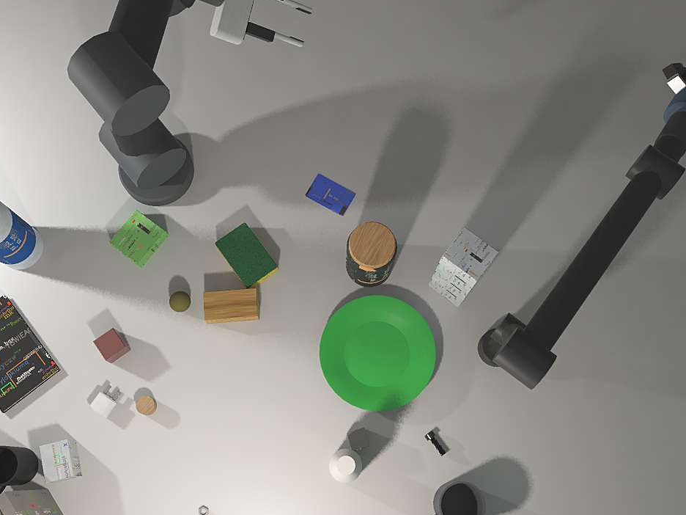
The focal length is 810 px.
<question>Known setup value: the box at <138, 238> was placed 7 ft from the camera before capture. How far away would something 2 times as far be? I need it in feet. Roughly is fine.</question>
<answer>14 ft</answer>
